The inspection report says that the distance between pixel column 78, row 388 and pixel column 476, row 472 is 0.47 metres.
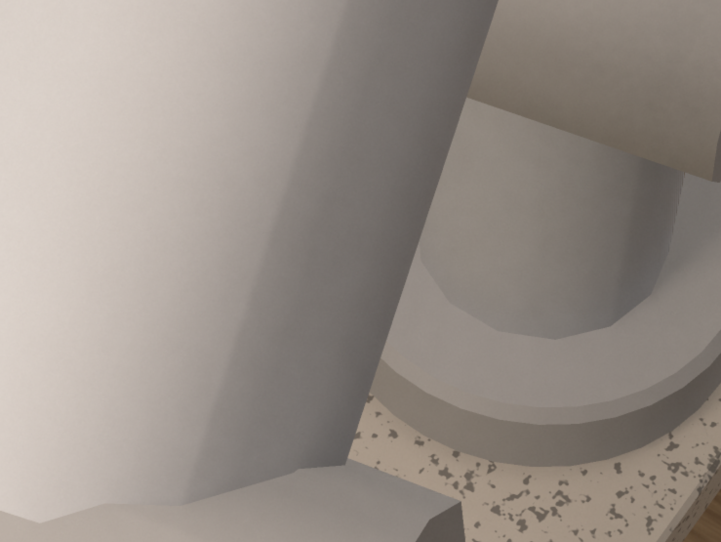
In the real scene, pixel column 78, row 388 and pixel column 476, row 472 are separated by 0.47 metres, point to point.
